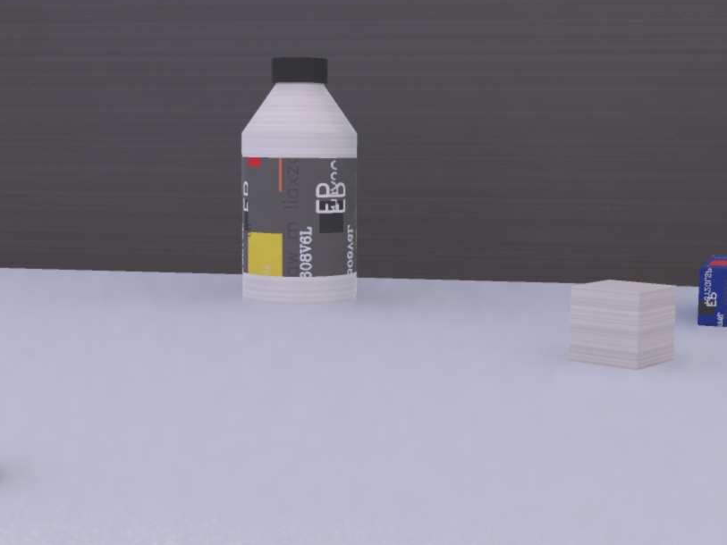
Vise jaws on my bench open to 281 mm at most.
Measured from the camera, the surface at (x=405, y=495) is 296 mm away.
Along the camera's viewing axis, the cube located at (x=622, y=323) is 464 mm out.
